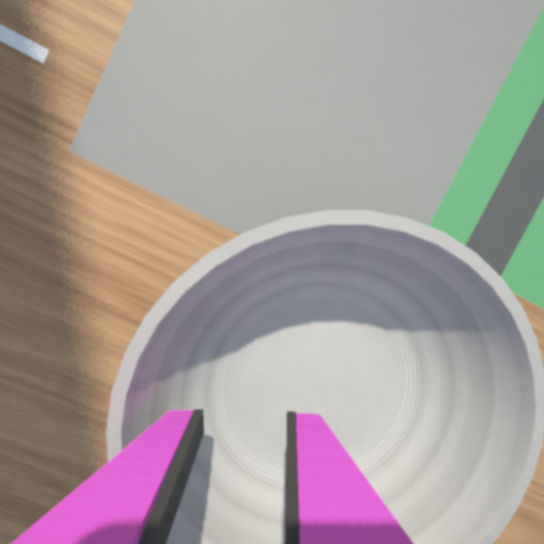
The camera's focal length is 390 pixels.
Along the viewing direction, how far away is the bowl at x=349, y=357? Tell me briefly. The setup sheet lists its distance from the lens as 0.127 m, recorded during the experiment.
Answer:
According to the information above, 0.127 m.
